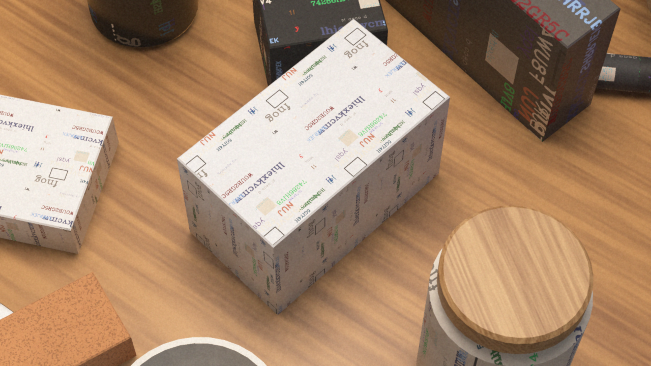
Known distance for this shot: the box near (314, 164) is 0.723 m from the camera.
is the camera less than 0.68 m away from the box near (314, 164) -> Nope.
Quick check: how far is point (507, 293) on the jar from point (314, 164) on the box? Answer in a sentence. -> A straight line from point (507, 293) on the jar to point (314, 164) on the box would be 0.145 m long.
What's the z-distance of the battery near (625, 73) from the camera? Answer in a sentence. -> The range from the camera to the battery near (625, 73) is 0.833 m.
